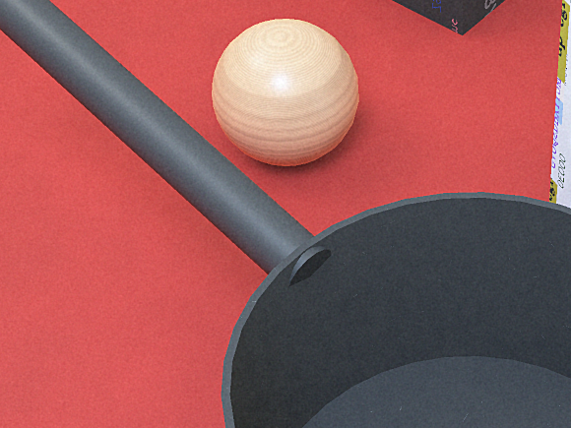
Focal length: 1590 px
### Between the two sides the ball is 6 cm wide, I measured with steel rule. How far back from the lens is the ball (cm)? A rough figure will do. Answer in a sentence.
The depth is 64 cm.

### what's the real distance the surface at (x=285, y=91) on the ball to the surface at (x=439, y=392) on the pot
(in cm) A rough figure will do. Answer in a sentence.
I get 14 cm.

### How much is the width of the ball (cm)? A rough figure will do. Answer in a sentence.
You said it's 6 cm.

